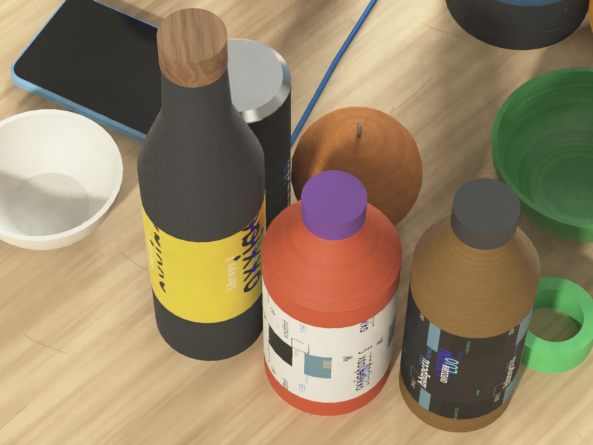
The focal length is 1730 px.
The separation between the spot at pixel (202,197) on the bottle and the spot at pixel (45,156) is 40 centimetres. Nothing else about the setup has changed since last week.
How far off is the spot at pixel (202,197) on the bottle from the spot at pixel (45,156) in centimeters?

40 centimetres

